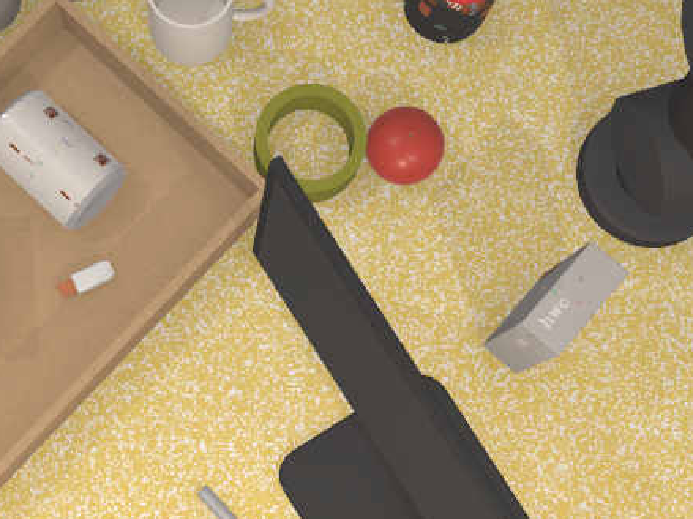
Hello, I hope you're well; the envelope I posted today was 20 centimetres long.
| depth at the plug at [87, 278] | 133 centimetres |
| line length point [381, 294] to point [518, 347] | 15 centimetres |
